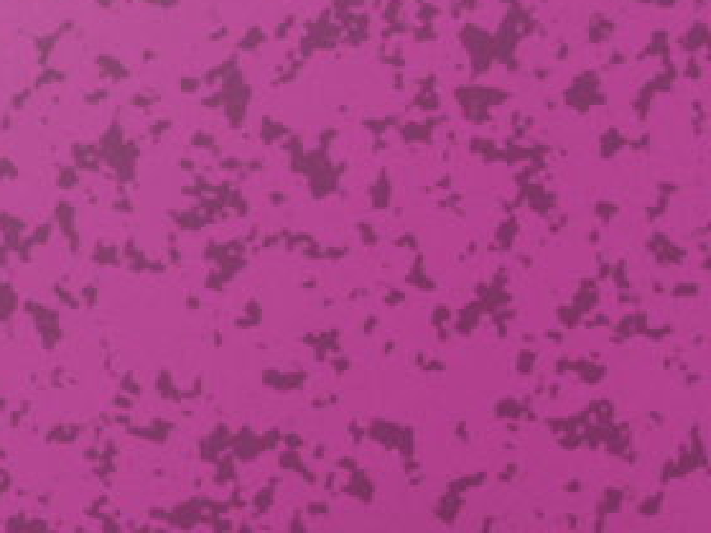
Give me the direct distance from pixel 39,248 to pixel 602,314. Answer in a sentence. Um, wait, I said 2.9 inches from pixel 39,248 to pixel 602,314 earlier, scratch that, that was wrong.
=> I'd say 1.9 inches.
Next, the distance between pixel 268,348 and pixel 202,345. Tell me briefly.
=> Estimated: 0.2 inches.
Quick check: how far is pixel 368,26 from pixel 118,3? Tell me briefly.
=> Somewhere around 0.8 inches.
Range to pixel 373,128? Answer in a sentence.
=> I'd estimate 5.1 inches.
